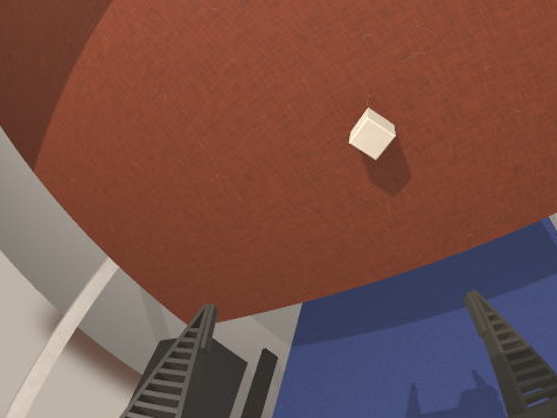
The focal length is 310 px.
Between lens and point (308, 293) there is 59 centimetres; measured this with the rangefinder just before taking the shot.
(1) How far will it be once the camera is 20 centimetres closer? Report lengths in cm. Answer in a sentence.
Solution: It works out to 39 centimetres.
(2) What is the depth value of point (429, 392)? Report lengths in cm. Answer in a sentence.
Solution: In camera coordinates, point (429, 392) has a depth of 64.9 centimetres.
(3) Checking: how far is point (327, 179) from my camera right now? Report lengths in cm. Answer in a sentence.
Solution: The range from the camera to point (327, 179) is 42.3 centimetres.
